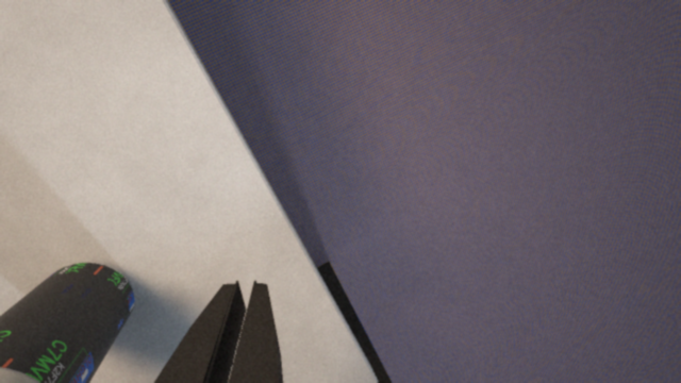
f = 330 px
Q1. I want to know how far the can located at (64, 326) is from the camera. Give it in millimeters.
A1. I'd say 195 mm.

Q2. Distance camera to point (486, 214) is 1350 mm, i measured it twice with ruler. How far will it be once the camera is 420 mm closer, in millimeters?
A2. That would be 930 mm.

